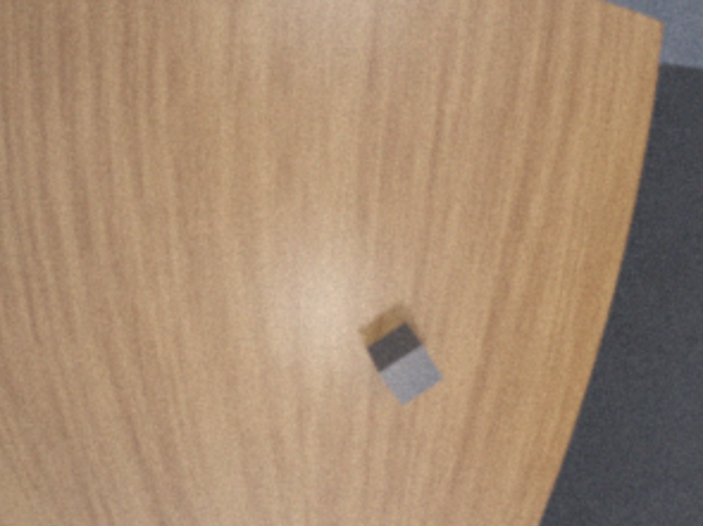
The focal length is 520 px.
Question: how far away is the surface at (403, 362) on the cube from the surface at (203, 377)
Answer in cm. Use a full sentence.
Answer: The distance from the surface at (403, 362) on the cube to the surface at (203, 377) is 15 cm.

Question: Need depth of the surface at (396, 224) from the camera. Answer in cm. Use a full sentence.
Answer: In camera coordinates, the surface at (396, 224) has a depth of 37 cm.

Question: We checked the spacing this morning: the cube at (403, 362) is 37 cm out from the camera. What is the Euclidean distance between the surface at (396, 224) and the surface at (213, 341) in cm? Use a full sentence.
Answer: The surface at (396, 224) and the surface at (213, 341) are 16 cm apart.

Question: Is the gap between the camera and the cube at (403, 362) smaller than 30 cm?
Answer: no

